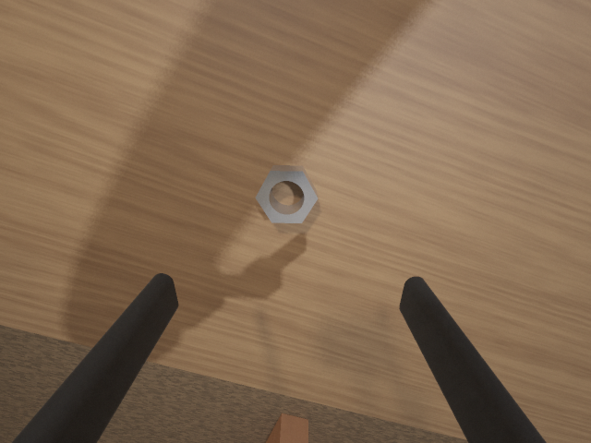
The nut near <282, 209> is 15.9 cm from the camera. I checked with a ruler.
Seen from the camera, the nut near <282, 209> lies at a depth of 15.9 cm.
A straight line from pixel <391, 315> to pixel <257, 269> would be 11.5 cm long.
